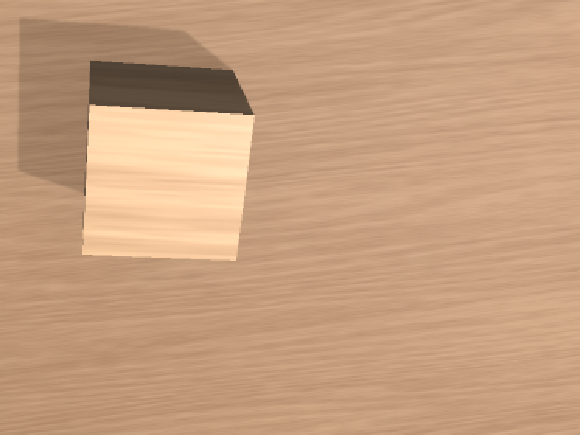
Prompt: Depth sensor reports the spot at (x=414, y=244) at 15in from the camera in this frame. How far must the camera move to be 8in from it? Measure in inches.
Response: 7in

